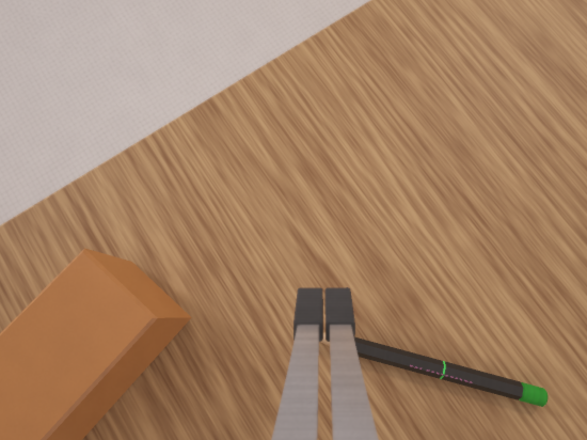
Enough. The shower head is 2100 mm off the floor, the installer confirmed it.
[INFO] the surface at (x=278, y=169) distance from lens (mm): 268
